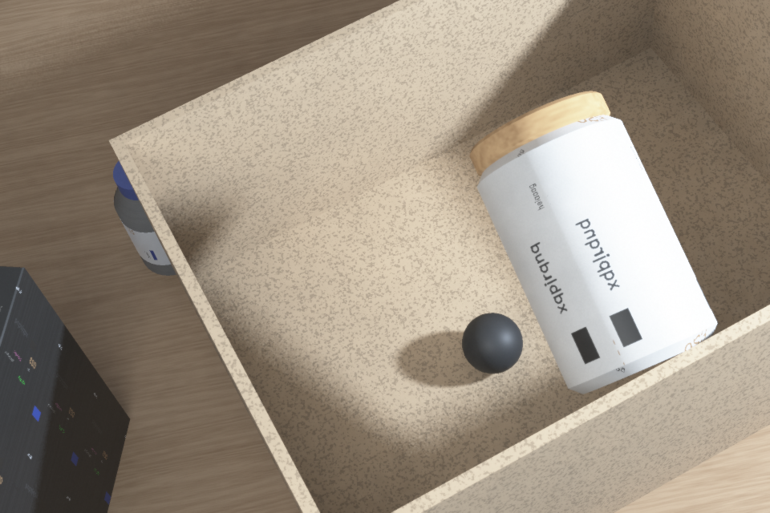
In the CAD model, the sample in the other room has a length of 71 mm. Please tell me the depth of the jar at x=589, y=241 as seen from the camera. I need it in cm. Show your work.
Real span ≈ 14.7 cm
Endpoints: (531, 110), (648, 367)
Span in the image = √((648 − 531)² + (367 − 110)²) = 282 px
Focal length ≈ 1310 px
Distance = focal length × real span ÷ span in the image = 1310 × 14.7 ÷ 282 = 68.3 cm
